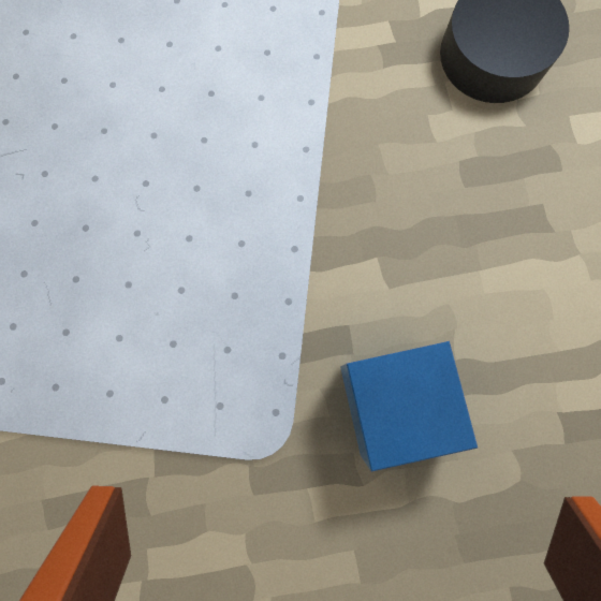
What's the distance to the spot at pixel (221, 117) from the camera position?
8.8in
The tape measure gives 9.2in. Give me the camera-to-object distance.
9.2in
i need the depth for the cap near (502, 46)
8.5in
